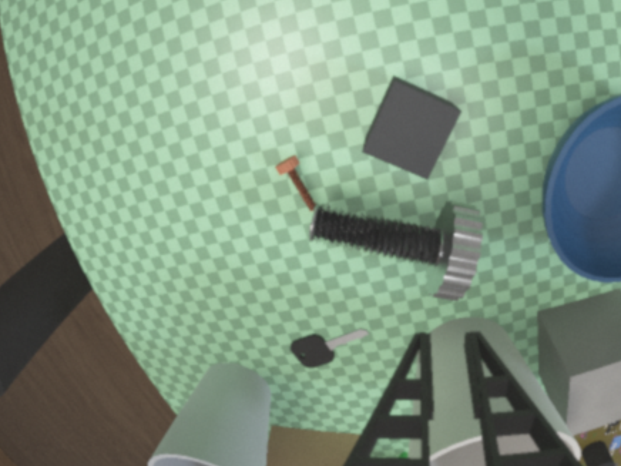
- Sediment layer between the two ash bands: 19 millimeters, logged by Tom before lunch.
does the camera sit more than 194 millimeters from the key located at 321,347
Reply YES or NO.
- YES
